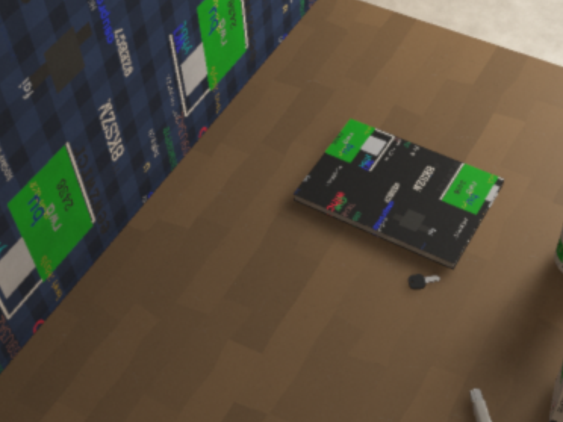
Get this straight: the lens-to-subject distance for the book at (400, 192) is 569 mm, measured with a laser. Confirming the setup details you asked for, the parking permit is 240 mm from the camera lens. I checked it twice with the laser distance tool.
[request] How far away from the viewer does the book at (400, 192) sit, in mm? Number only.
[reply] 569
